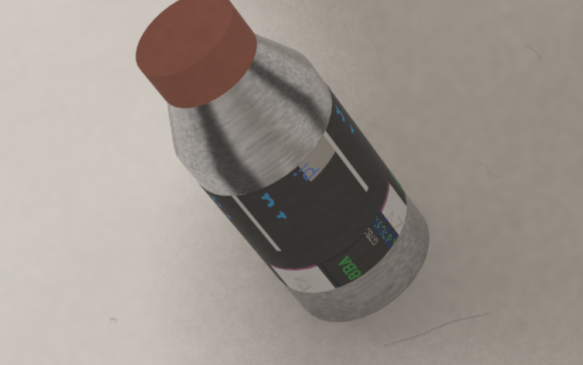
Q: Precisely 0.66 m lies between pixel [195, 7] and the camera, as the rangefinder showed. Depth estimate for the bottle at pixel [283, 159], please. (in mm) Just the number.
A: 661
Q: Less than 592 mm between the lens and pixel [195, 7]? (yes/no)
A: no
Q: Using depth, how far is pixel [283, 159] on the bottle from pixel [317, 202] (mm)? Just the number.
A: 24
